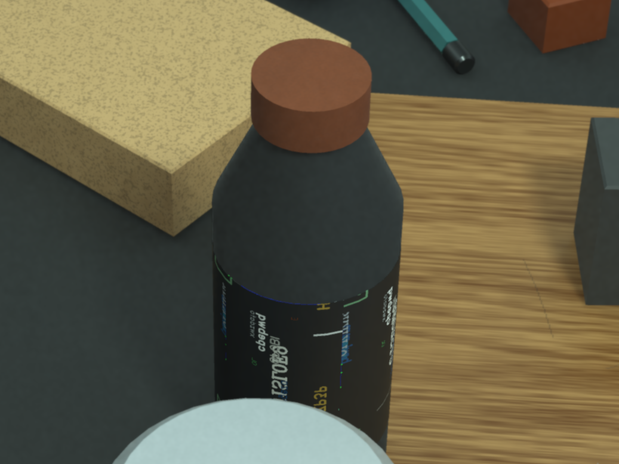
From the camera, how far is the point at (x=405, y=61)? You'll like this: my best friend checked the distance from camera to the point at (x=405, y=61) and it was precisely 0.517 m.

0.517 m.

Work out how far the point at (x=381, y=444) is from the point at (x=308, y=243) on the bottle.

0.067 m.

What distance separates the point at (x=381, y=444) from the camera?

0.401 m.

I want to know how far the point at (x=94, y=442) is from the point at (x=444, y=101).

0.144 m.

